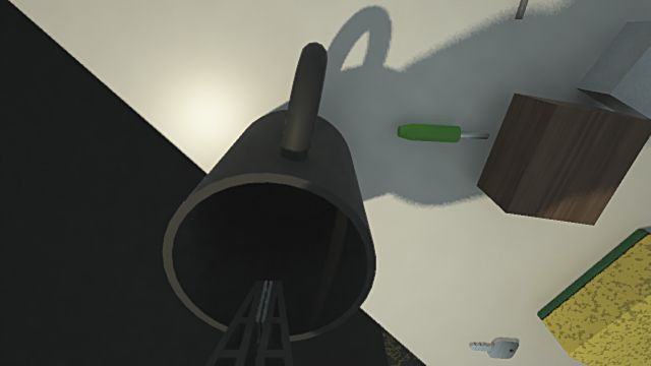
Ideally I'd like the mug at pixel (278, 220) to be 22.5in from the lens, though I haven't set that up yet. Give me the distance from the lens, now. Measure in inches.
7.7
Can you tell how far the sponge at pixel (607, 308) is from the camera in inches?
8
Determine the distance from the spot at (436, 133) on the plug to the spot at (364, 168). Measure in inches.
1.8
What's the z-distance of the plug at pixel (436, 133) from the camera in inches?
6.7
